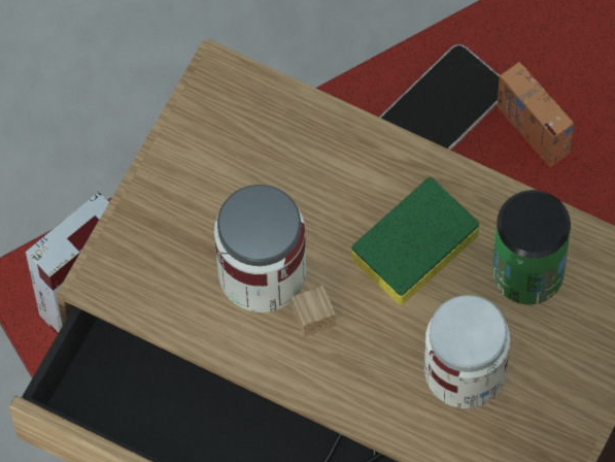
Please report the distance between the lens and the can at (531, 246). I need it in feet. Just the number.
10.9
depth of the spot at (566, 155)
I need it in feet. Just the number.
12.5
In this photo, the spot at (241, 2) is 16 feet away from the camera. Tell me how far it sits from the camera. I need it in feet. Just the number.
16
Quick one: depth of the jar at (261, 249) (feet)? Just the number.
11.6
